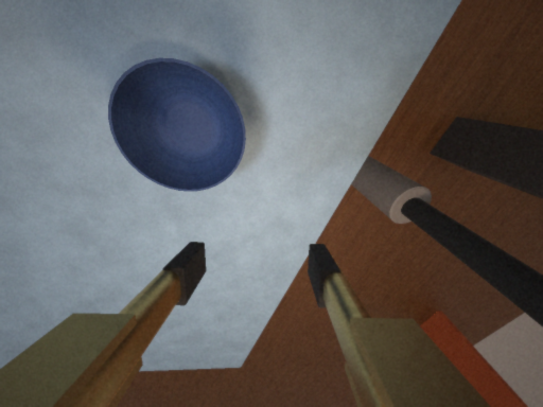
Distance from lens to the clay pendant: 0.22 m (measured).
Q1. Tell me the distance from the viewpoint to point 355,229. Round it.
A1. ~1.39 m.

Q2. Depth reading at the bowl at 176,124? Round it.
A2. ~0.28 m.

